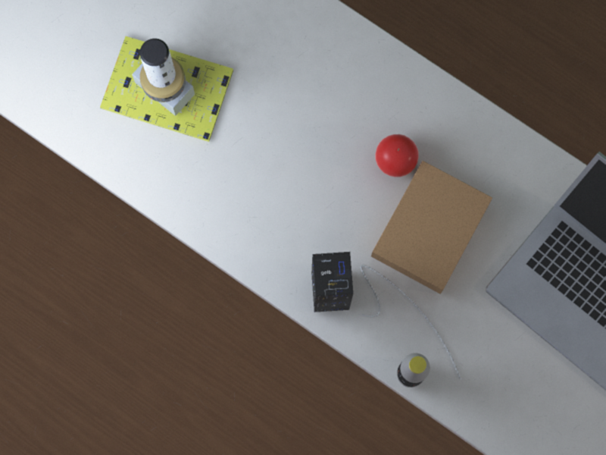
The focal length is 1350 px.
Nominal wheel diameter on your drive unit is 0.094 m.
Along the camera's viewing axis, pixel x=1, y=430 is 3.27 m out.
